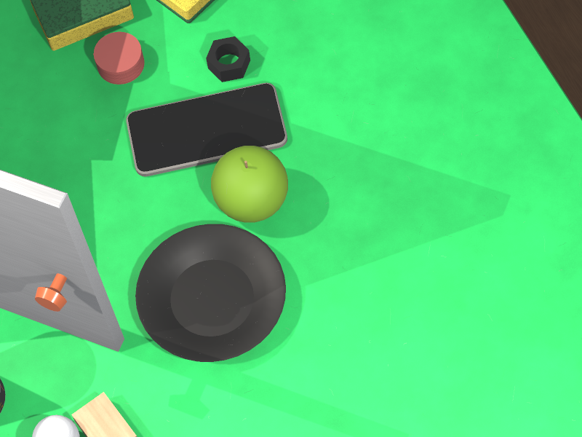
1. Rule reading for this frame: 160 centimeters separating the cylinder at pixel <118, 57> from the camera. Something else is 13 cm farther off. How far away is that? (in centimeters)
173 cm.
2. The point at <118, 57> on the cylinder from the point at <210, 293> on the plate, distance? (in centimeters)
Roughly 27 cm.
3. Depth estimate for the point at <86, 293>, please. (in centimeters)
Roughly 137 cm.
